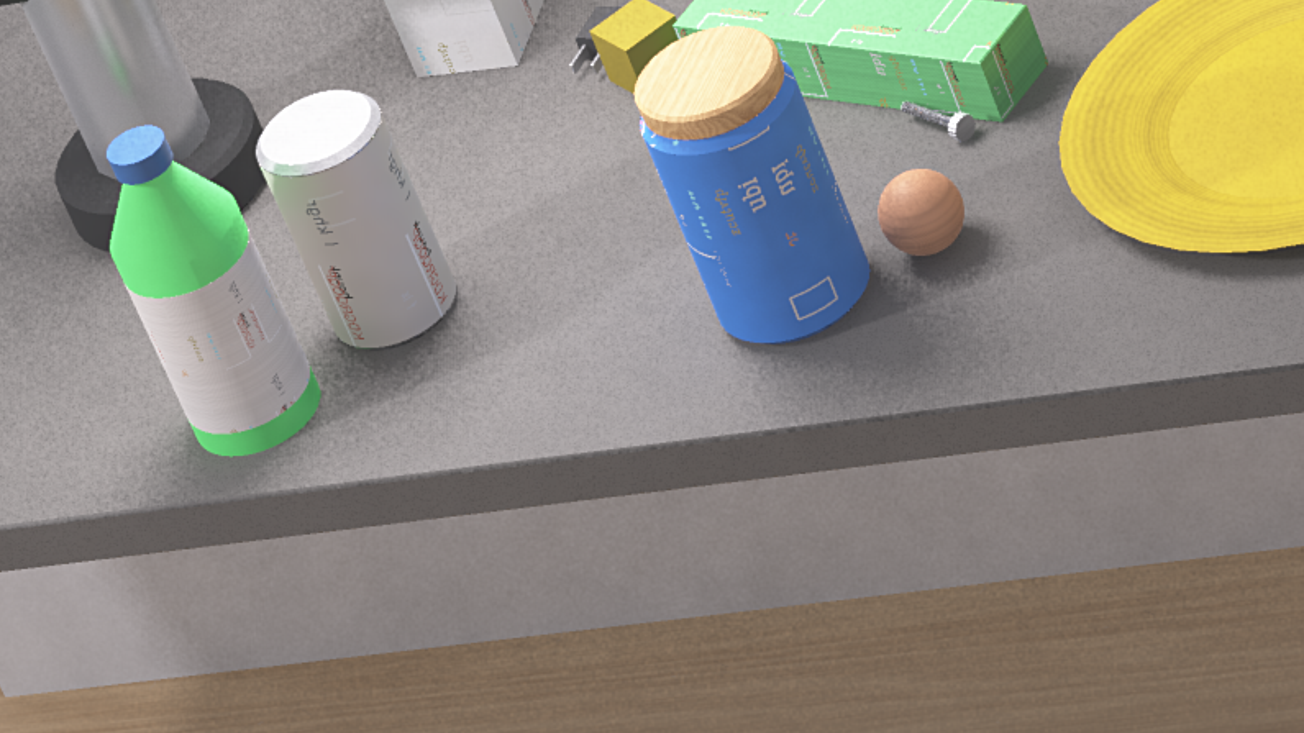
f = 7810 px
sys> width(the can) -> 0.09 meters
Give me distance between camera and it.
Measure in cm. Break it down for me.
Physical size ~ 9.0 cm (your figure)
Edge pixels: (298, 246), (416, 193)
Size in pixels = sqrt((416 - 298)**2 + (246 - 193)**2) = 129 px
Distance from the camera = focal length * physical size / size in pixels = 7810 * 9.0 / 129 = 544.9 cm
